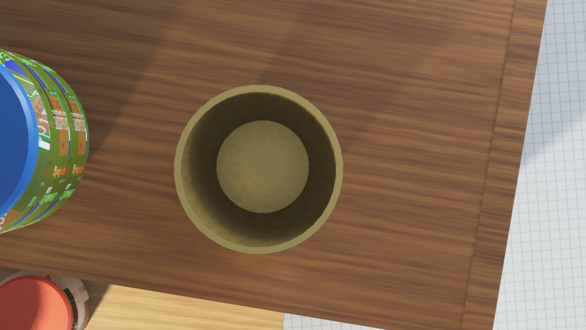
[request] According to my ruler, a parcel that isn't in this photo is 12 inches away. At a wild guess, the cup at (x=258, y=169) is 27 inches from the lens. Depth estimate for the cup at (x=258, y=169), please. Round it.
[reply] Approximately 31 inches.
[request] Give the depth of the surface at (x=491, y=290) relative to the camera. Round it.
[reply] Approximately 31 inches.
